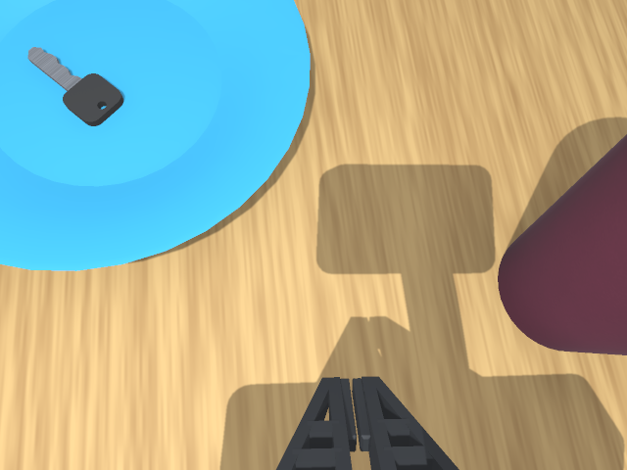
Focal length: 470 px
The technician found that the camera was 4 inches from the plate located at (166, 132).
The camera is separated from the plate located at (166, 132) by 4 inches.
